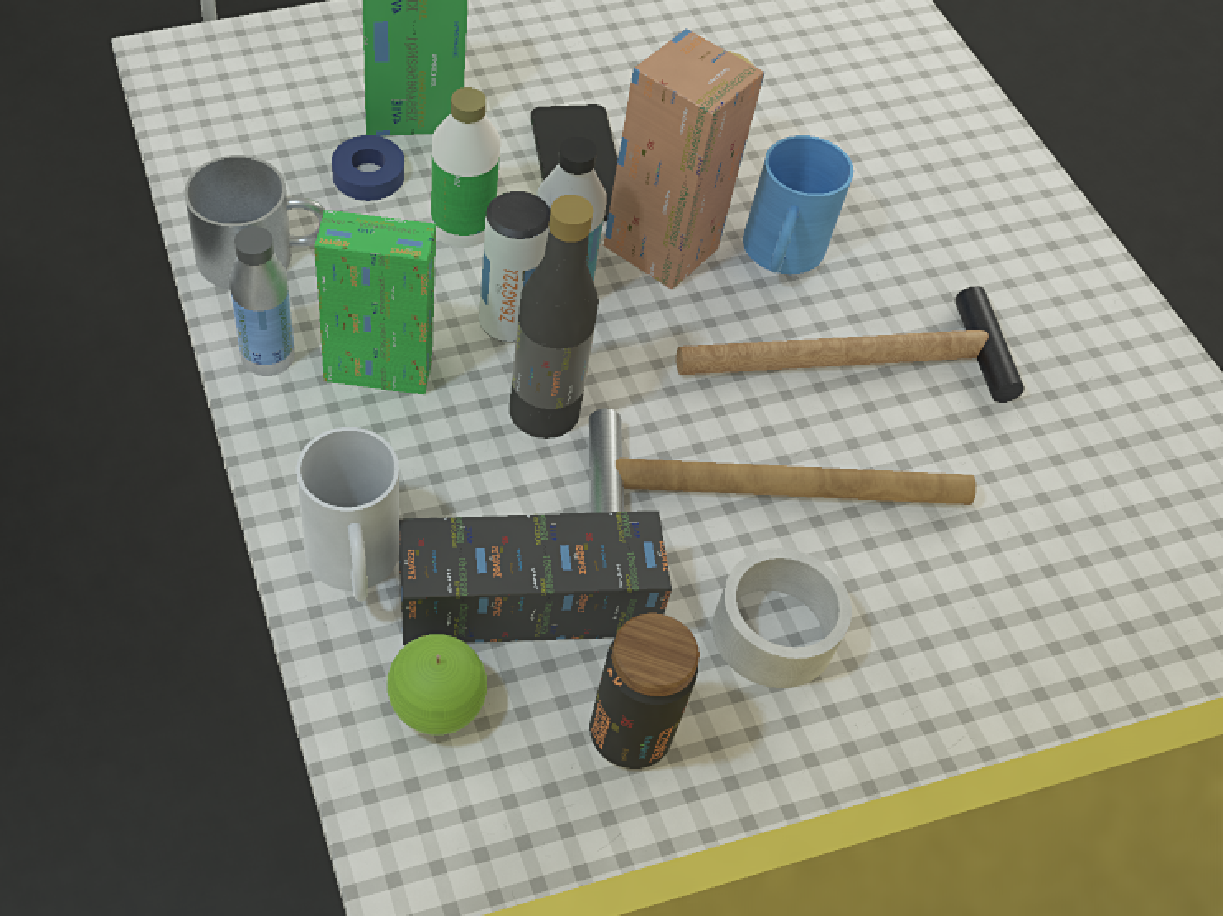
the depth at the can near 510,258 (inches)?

Approximately 44.6in.

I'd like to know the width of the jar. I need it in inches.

Approximately 2.3in.

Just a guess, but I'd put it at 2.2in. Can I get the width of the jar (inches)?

Approximately 2.3in.

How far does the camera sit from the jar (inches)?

Approximately 35.6in.

